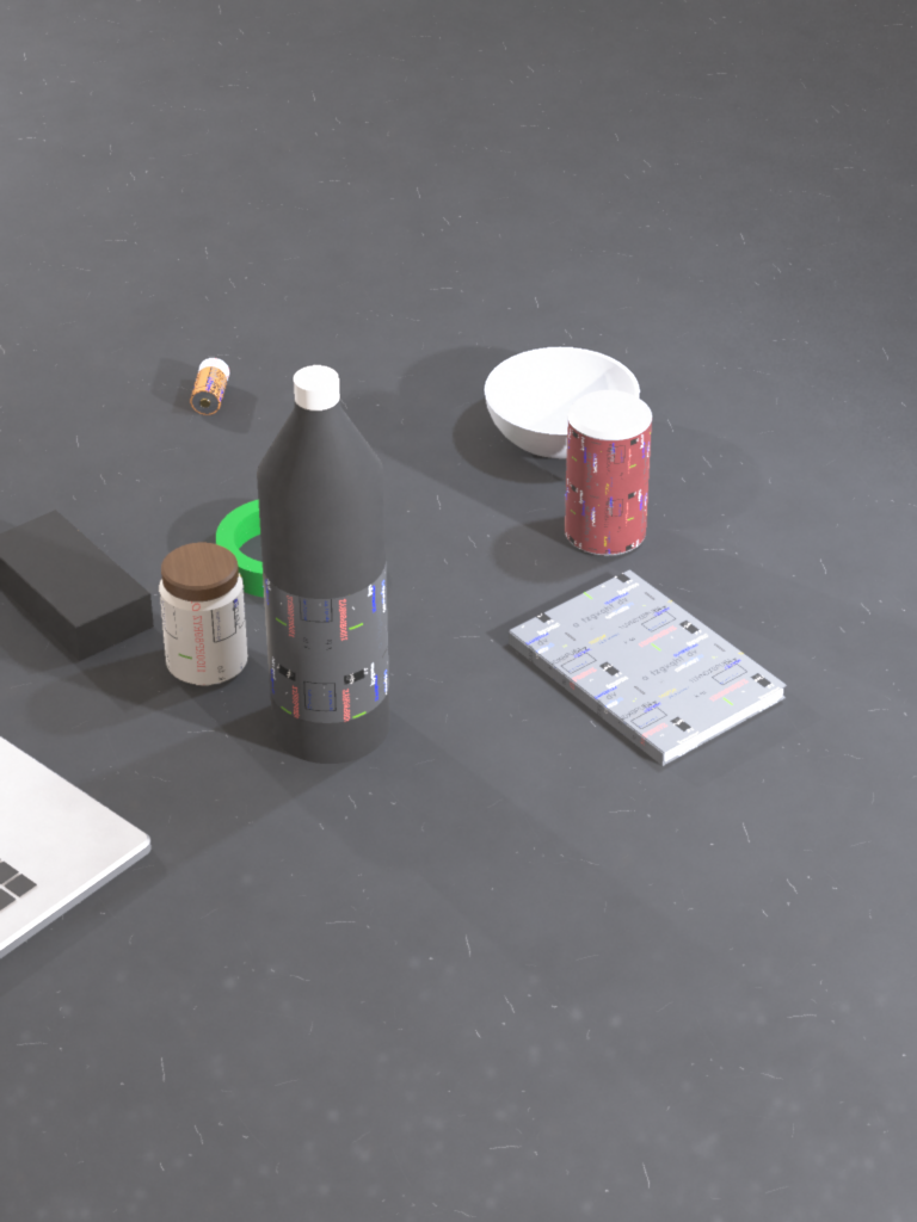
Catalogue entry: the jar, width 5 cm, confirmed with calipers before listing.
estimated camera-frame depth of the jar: 165 cm
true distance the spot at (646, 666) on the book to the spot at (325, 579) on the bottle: 25 cm
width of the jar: 5 cm
